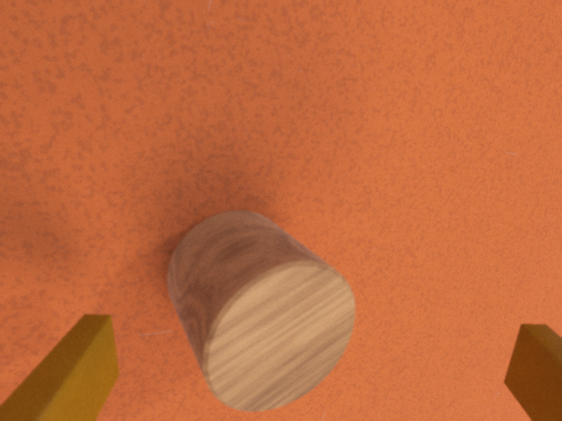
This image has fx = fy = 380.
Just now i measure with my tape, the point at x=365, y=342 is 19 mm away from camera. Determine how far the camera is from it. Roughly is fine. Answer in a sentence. Roughly 19 centimeters. The 19 mm figure must have the wrong number or unit.
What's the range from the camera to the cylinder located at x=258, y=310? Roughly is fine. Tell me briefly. Maybe 9 centimeters.
